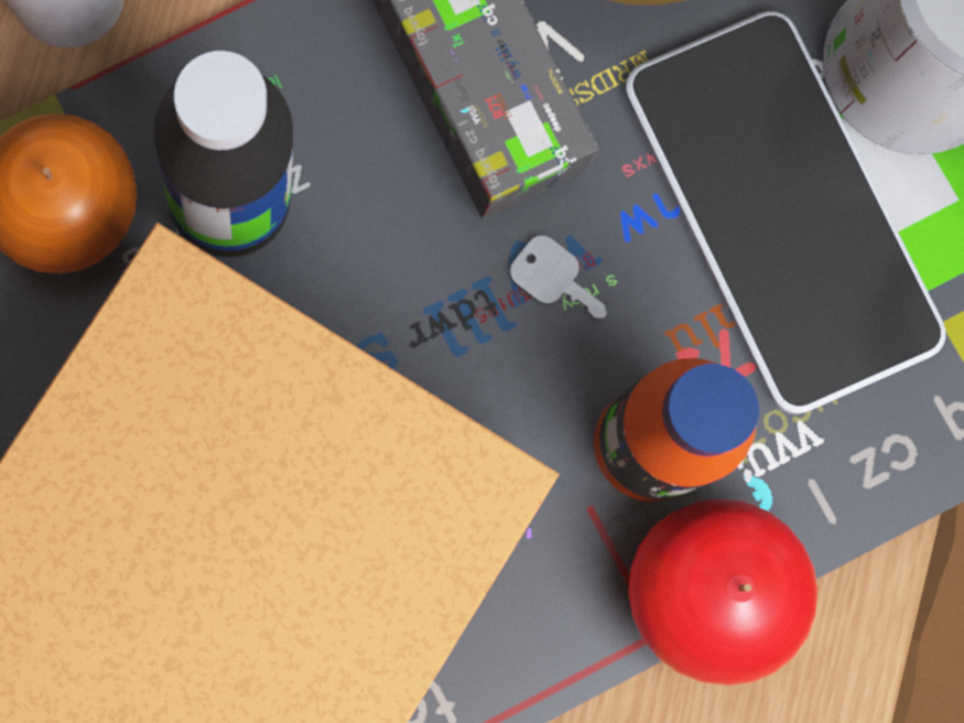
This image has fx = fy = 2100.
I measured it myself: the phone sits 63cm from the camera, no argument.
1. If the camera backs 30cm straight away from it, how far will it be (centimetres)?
93cm
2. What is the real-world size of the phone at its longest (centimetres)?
about 11cm
